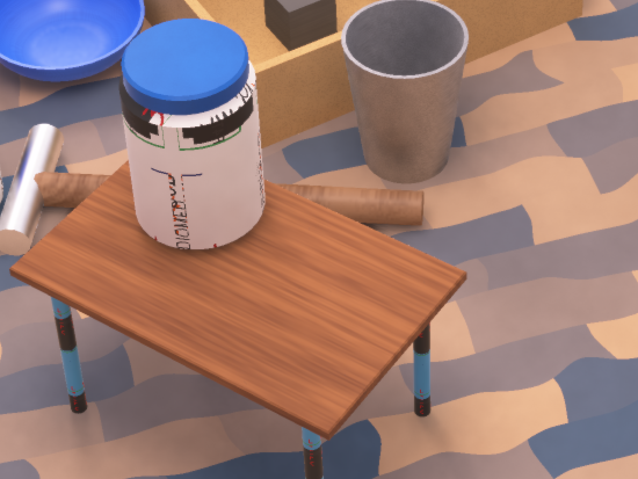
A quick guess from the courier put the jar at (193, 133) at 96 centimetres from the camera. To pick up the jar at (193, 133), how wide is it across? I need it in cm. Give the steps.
Depth ~ 120.6 cm
Edges: (127, 141), (258, 126)
Size in pixels = sqrt((258 - 127)**2 + (141 - 126)**2) = 132 px
Focal length ~ 2020 px
Actual size = depth * size in pixels / focal length = 120.6 * 132 / 2020 = 7.9 cm
